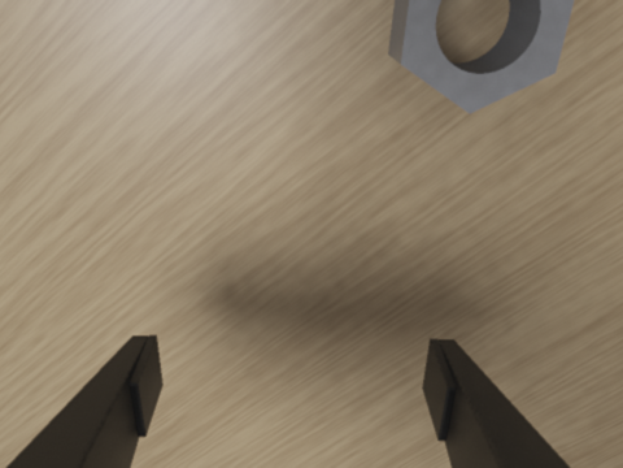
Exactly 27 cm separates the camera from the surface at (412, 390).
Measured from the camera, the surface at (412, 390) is 27 cm away.
